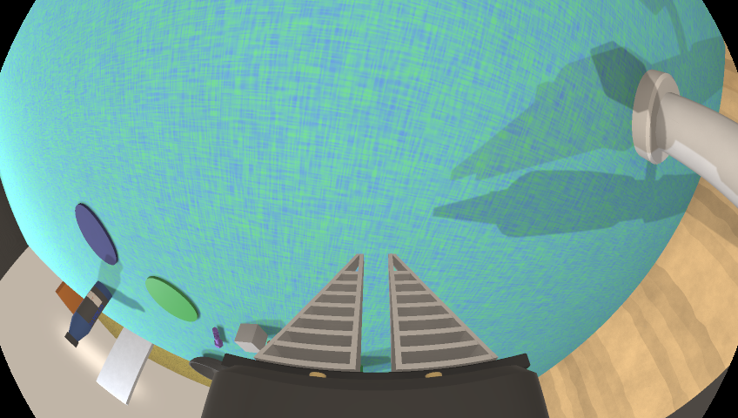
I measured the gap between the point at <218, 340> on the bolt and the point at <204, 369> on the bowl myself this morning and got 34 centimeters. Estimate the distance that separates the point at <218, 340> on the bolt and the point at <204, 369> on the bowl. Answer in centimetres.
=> 34 centimeters
